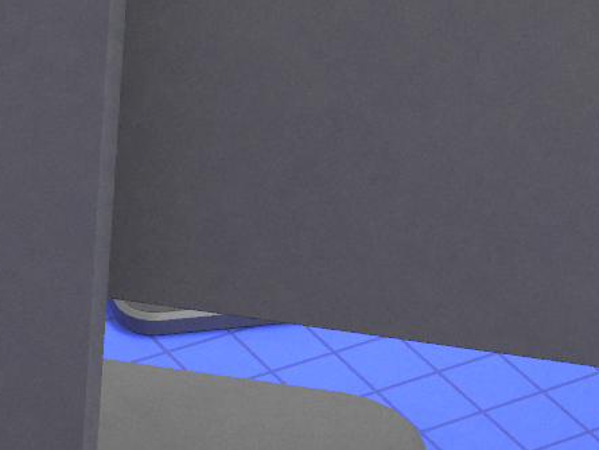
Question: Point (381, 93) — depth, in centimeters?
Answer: Maybe 67.7 cm.

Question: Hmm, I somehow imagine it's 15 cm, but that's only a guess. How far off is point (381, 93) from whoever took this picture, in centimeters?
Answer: Its depth is about 67.7 cm.

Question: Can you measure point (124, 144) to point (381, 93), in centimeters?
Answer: 6.3 cm or so.

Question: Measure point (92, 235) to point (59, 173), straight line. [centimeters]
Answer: About 1.7 cm.

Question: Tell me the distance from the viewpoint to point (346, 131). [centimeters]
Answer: Estimated at 68.3 cm.

